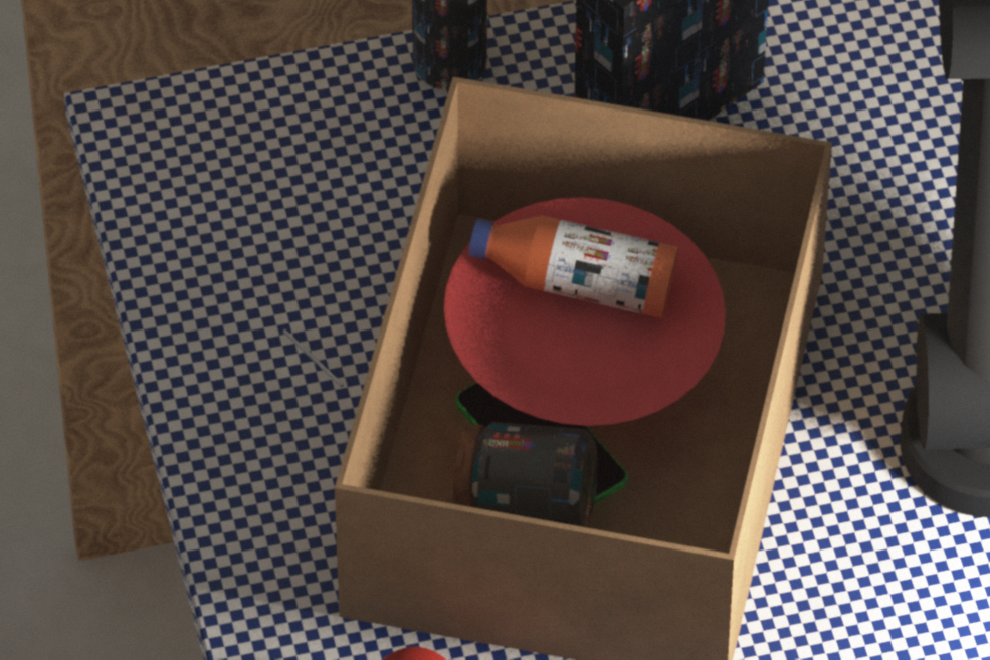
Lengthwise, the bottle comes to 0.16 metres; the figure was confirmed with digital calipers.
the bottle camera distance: 4.54 metres
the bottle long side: 0.16 metres
